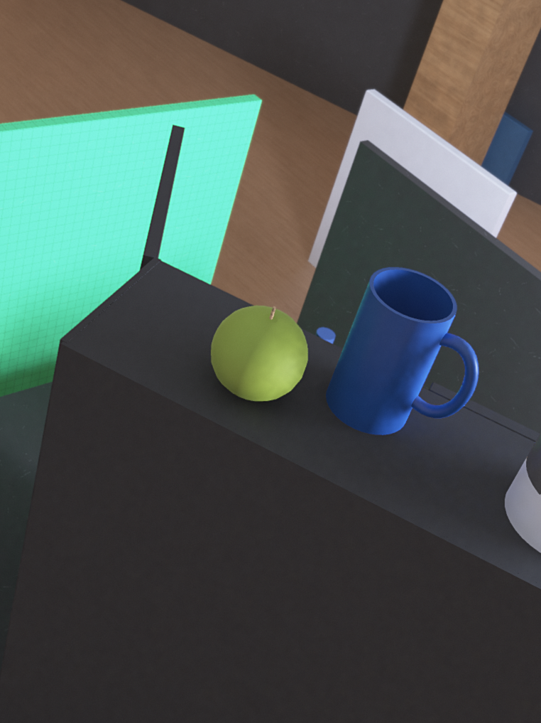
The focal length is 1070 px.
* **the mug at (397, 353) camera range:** 77 cm
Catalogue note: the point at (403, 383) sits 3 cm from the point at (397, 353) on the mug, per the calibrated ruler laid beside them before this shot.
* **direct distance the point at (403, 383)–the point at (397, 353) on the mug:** 3 cm
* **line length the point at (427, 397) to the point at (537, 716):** 26.1 cm
